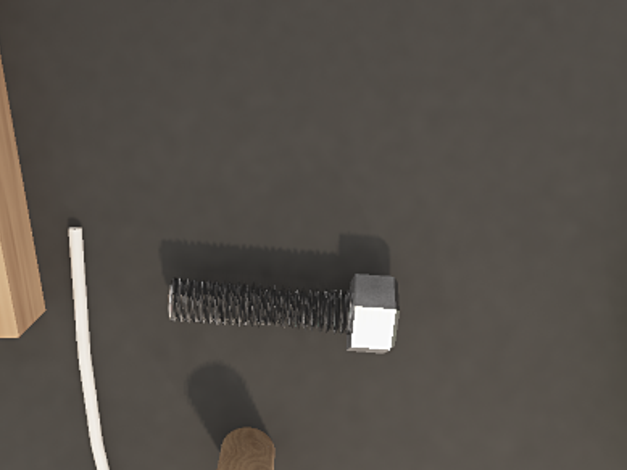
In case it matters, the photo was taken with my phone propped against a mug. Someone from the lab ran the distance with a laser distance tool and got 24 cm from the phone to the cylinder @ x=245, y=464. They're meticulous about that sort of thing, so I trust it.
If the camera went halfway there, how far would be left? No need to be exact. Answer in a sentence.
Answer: That comes to 12 cm.
